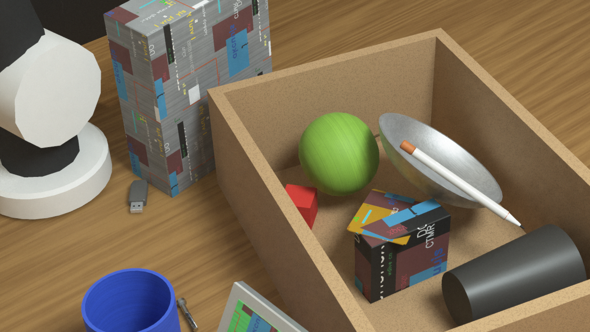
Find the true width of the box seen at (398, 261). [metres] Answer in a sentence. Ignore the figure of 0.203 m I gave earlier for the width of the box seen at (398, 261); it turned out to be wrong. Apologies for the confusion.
I'd put it at 0.093 m.
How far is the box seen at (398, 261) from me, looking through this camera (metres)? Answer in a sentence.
That's 0.871 m.
